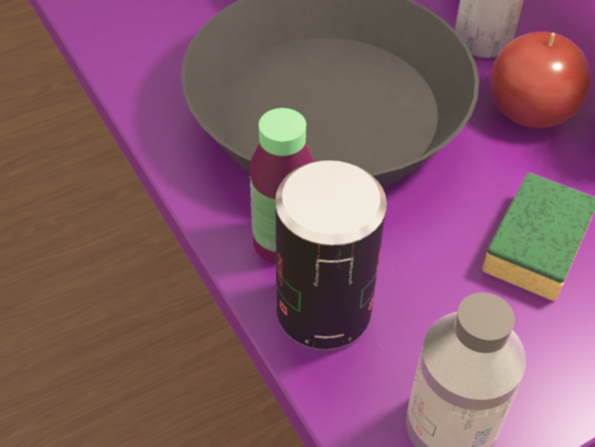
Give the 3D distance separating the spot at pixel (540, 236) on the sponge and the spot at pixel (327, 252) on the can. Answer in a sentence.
The direct distance between the spot at pixel (540, 236) on the sponge and the spot at pixel (327, 252) on the can works out to 19.4 centimeters.
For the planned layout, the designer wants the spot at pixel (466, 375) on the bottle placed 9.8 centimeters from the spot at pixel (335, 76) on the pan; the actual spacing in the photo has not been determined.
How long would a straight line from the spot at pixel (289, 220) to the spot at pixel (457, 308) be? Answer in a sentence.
The spot at pixel (289, 220) and the spot at pixel (457, 308) are 17 centimeters apart.
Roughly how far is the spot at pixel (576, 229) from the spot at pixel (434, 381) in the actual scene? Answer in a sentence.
Taking depth into account, the spot at pixel (576, 229) and the spot at pixel (434, 381) are 20.8 centimeters apart.
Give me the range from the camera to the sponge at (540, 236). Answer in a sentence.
Seen from the camera, the sponge at (540, 236) lies at a depth of 62.2 centimeters.
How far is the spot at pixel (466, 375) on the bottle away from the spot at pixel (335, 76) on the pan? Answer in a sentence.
The segment joining the spot at pixel (466, 375) on the bottle and the spot at pixel (335, 76) on the pan has a length of 36.7 centimeters.
